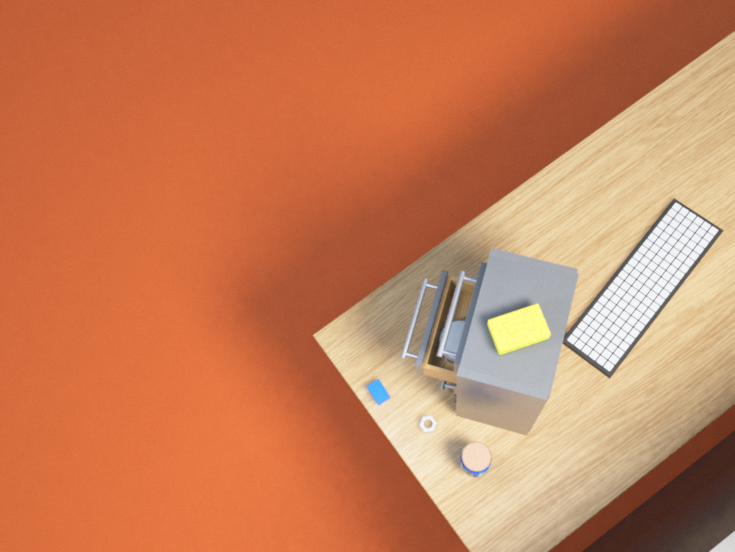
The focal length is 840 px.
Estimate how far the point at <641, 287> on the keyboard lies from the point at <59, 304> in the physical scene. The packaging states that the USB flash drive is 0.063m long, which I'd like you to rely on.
2m
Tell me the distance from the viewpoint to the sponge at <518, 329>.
1.41m
